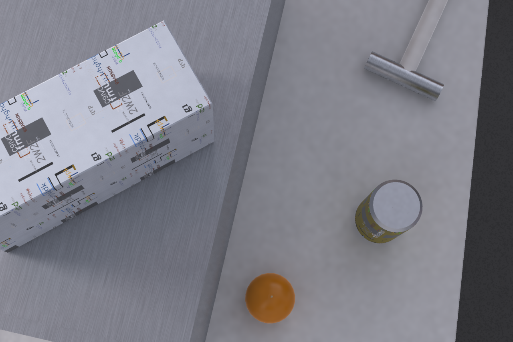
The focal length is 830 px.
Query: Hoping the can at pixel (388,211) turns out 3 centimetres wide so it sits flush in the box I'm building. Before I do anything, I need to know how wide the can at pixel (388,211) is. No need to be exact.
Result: 6 centimetres
